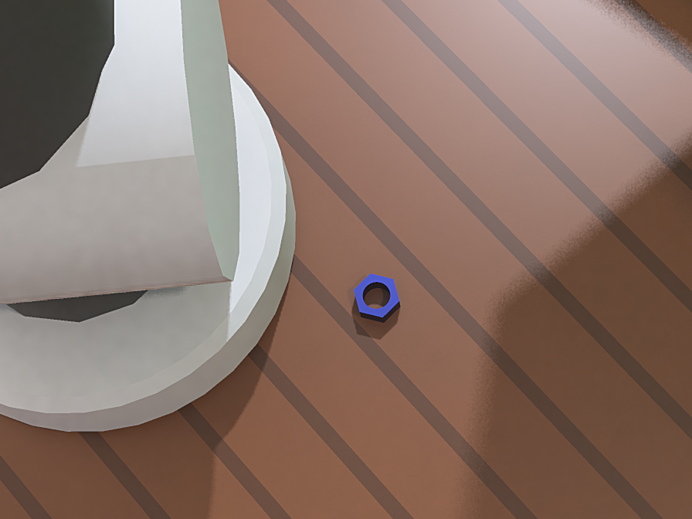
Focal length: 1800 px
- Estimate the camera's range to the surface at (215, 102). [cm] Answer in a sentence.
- The camera is separated from the surface at (215, 102) by 48.5 cm.
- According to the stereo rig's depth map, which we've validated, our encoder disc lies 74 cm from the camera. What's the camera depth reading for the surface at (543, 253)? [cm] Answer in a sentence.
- Along the camera's viewing axis, the surface at (543, 253) is 56.6 cm out.
